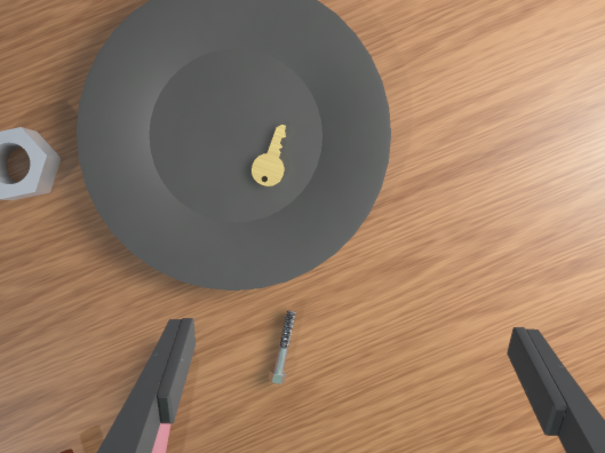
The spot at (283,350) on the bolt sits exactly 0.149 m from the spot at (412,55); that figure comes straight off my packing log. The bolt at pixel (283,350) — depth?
The depth is 0.253 m.
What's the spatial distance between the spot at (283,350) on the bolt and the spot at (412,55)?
I get 0.149 m.
